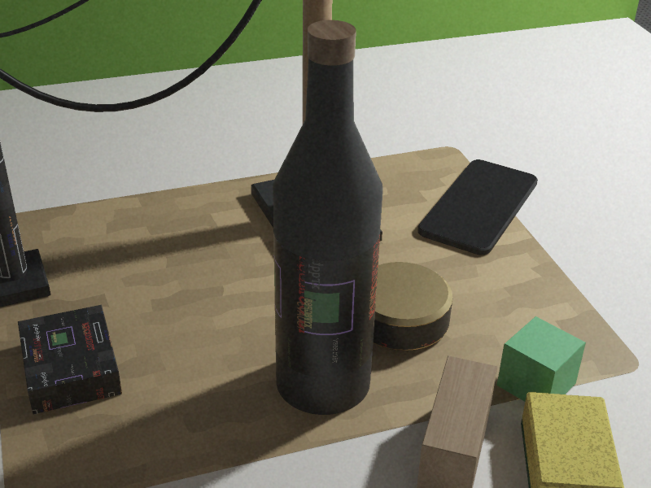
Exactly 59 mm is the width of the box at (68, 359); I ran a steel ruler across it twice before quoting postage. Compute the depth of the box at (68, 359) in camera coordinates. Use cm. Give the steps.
Real span = 5.9 cm (given)
Endpoints: (24, 367), (112, 350)
Span in pixels = √((112 − 24)² + (367 − 350)²) = 90 px
Focal length ≈ 940 px
Distance from the camera = focal length × real span ÷ span in pixels = 940 × 5.9 ÷ 90 = 61.6 cm
